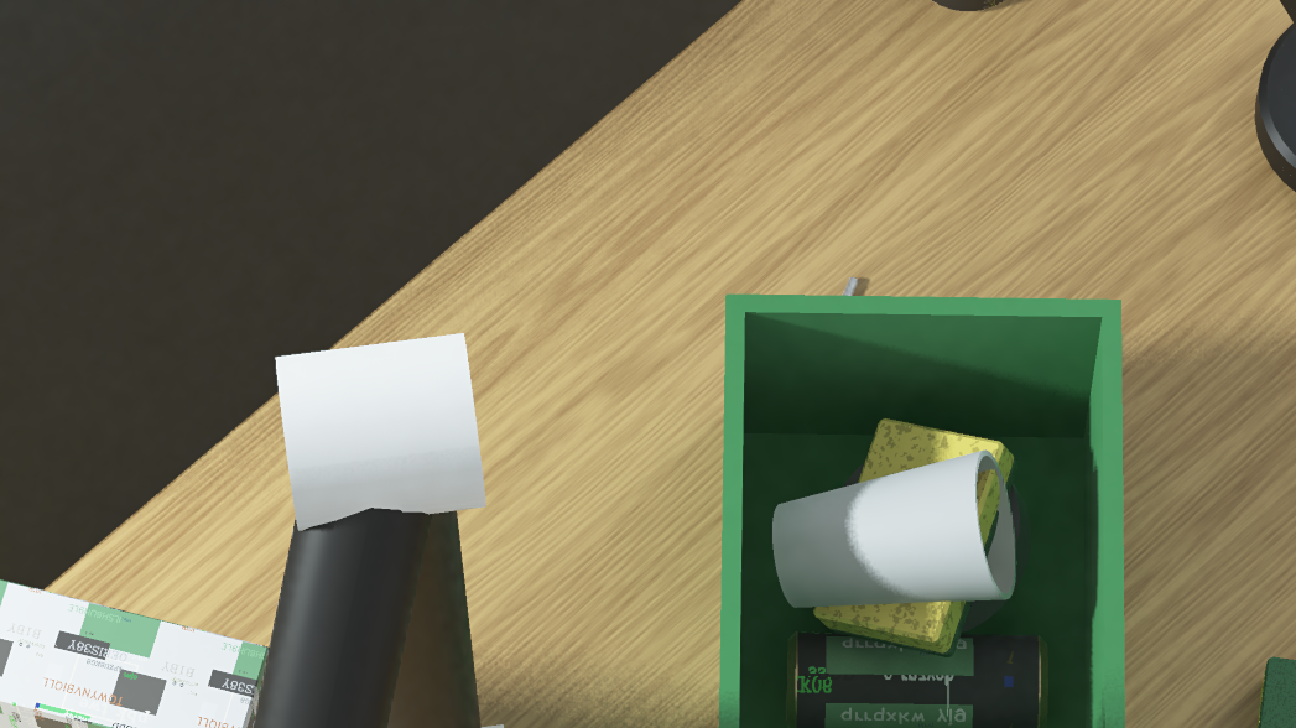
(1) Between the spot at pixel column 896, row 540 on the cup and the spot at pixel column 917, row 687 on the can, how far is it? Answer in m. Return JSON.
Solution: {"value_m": 0.1}
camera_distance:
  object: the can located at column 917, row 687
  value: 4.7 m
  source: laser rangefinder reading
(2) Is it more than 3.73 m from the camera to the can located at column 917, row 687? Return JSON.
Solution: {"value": true}
